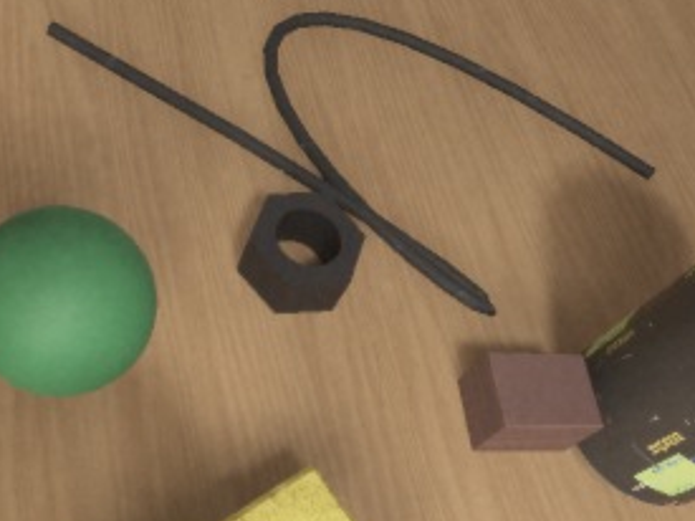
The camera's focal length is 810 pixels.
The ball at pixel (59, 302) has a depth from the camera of 0.207 m.
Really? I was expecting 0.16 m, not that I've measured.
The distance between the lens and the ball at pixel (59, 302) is 0.207 m.
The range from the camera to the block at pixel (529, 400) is 0.277 m.
